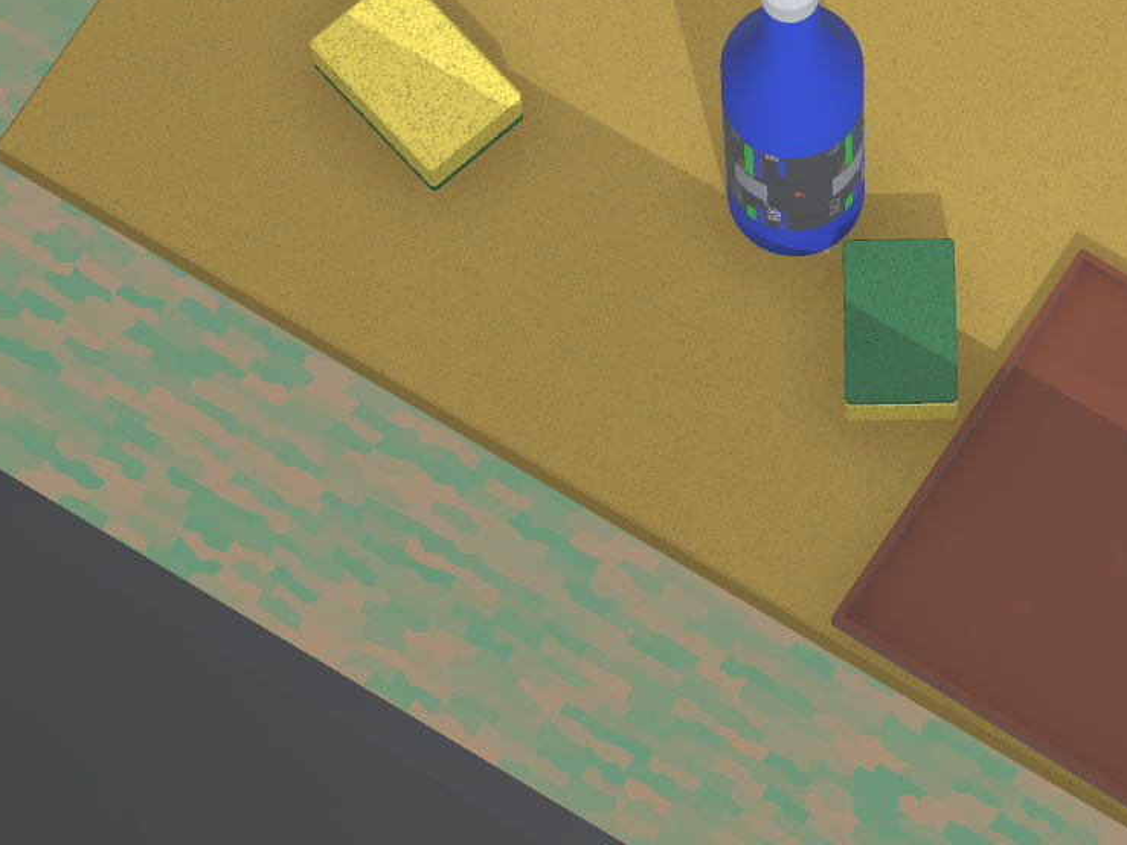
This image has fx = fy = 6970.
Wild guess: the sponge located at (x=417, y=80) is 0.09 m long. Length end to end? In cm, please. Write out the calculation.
Depth: about 384.3 cm
Edges: (349, 8), (483, 150)
Size in the image = sqrt((483 - 349)^2 + (150 - 8)^2) = 195 px
Actual size = depth * size in the image / focal length = 384.3 * 195 / 6970 = 10.8 cm
